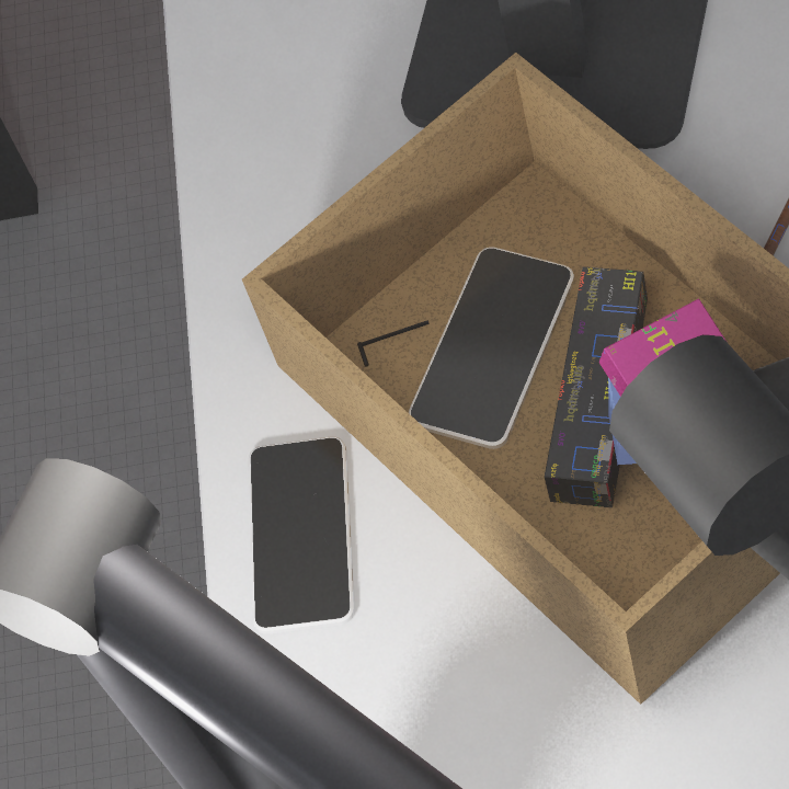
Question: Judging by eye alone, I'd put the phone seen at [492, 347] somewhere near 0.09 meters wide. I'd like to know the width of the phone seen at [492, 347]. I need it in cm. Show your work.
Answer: Distance from the camera: about 173.4 cm
Endpoints: (446, 327), (538, 365)
Size in the image = sqrt((538 - 446)^2 + (365 - 327)^2) = 100 px
Focal length: about 2410 px
Physical size = distance from the camera * size in the image / focal length = 173.4 * 100 / 2410 = 7.2 cm
